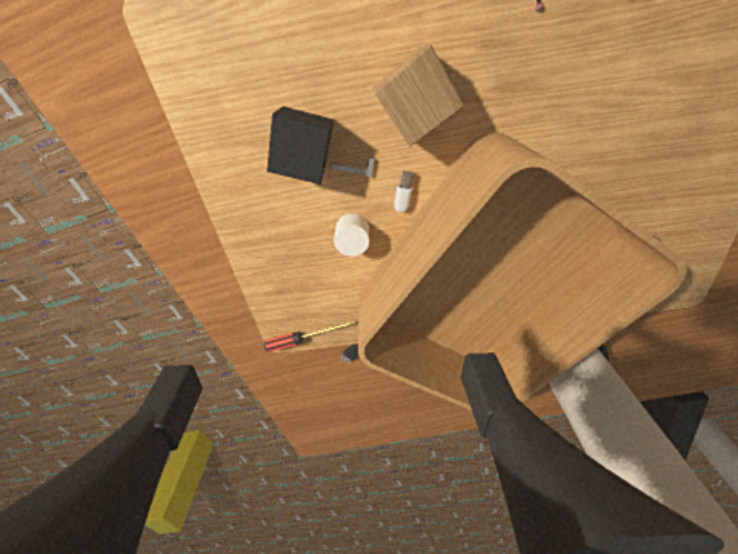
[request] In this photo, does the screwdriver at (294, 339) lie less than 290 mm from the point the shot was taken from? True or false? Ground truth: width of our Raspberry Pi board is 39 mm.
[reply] False.
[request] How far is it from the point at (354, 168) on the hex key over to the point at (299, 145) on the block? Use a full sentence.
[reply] The straight-line distance between the point at (354, 168) on the hex key and the point at (299, 145) on the block is 67 mm.
